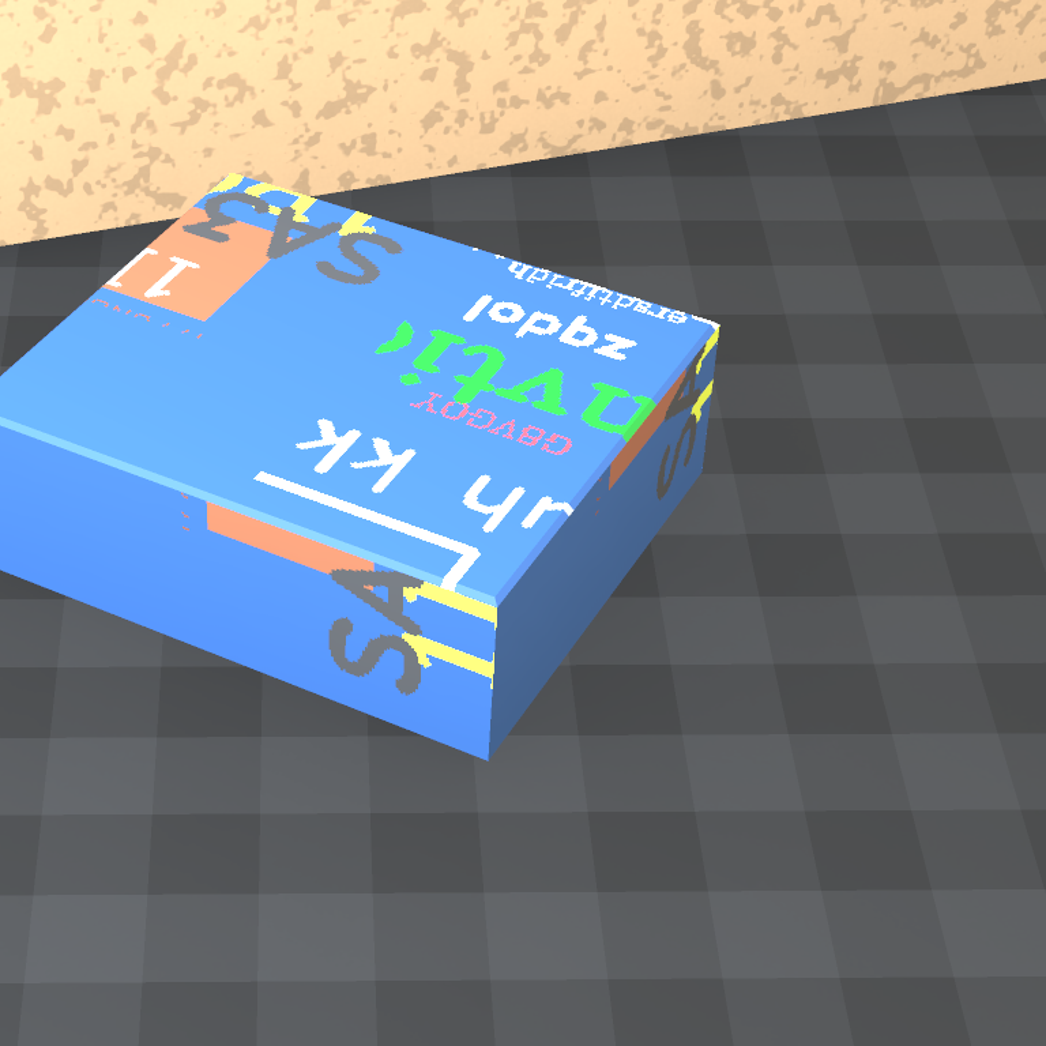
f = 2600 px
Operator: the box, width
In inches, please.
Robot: 3.5 inches.
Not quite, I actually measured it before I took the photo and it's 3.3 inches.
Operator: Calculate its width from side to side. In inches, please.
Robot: 3.3 inches.
